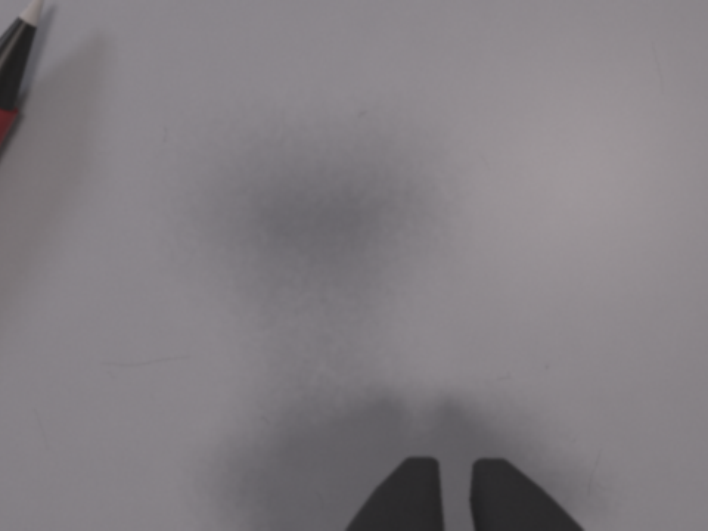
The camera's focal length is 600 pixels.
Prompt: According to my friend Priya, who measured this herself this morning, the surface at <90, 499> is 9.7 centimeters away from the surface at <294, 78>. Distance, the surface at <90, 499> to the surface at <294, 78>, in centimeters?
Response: 9.7 cm

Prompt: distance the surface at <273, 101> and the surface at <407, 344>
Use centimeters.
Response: around 5.3 cm

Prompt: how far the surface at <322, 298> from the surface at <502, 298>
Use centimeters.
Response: around 3.4 cm

